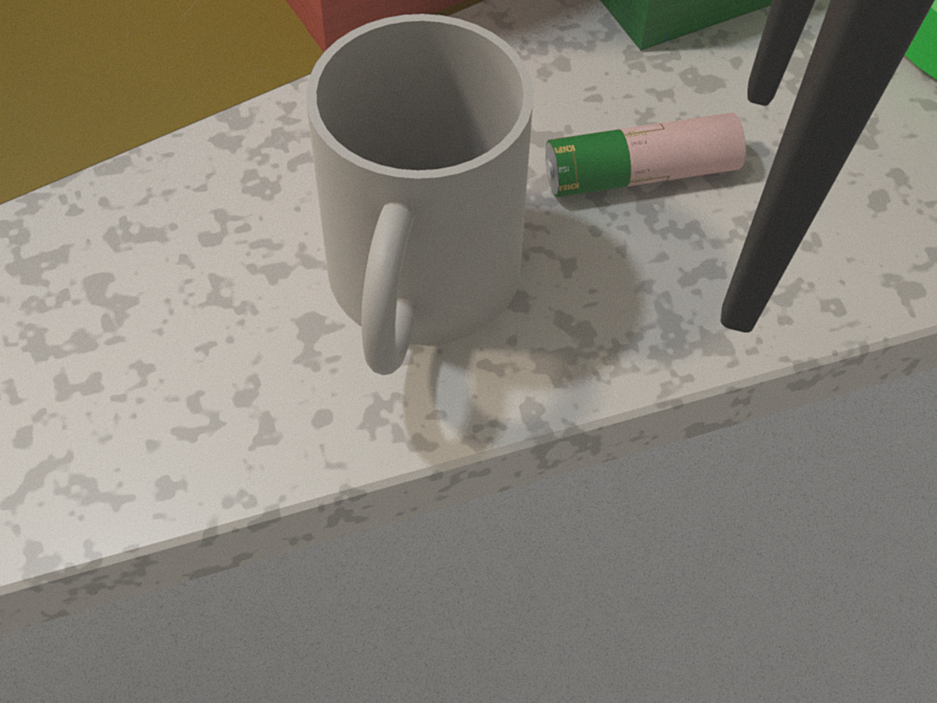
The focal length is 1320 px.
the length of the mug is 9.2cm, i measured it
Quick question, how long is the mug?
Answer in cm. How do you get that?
Real span ≈ 9.2 cm, as given
No estimate is needed, so the answer is 9.2 cm.
